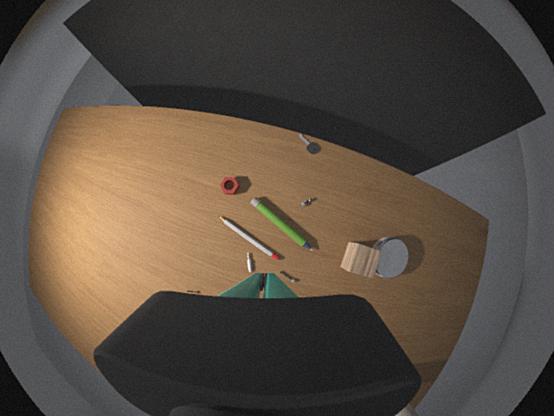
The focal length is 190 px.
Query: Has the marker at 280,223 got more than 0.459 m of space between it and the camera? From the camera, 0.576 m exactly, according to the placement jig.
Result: yes
